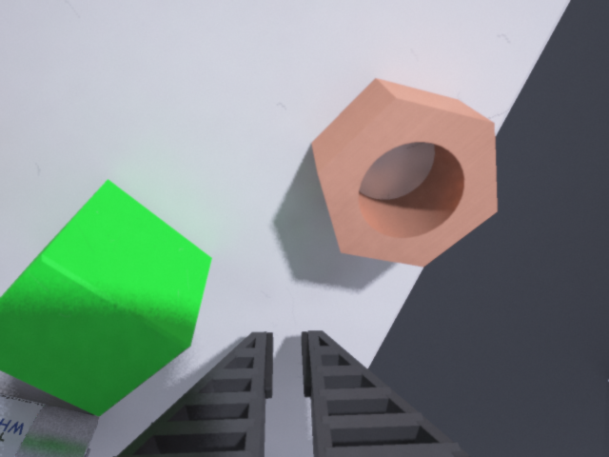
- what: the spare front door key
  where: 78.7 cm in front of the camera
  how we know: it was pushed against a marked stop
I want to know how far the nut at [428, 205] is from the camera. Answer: 10.4 cm
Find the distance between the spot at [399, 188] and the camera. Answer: 11.3 cm
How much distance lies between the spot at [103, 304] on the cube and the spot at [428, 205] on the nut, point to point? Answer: 8 cm
